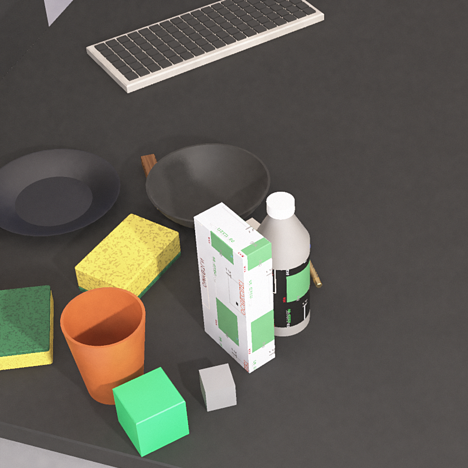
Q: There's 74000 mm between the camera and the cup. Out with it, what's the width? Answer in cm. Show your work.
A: 74000 mm can't be right, so I'll go by the picture.
Distance from the camera ≈ 112.4 cm
Edges: (74, 359), (144, 328)
Size in the image = sqrt((144 - 74)^2 + (359 - 328)^2) = 77 px
Focal length ≈ 1090 px
True size = distance from the camera * size in the image / focal length = 112.4 * 77 / 1090 = 7.9 cm
